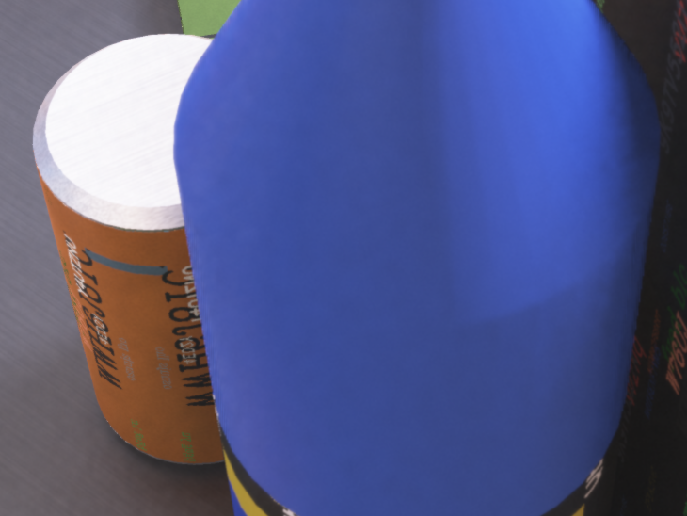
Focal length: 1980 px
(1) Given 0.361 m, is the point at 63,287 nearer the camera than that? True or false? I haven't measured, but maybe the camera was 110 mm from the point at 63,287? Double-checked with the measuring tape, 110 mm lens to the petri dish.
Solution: False
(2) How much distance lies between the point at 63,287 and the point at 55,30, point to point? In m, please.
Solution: Roughly 0.112 m
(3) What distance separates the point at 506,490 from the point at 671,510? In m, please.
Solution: Roughly 0.089 m
